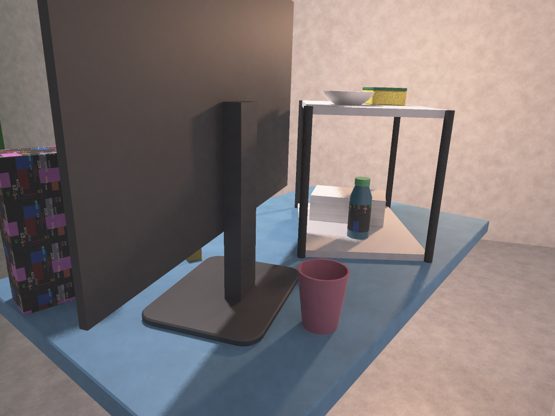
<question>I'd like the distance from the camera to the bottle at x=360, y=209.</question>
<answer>Its depth is about 78.4cm.</answer>
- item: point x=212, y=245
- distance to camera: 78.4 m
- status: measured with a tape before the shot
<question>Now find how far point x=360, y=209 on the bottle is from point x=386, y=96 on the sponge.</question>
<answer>About 23.1cm.</answer>
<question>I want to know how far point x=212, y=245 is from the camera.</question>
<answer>That 78.4 m doesn't fit this picture. I'd estimate 78.4cm.</answer>
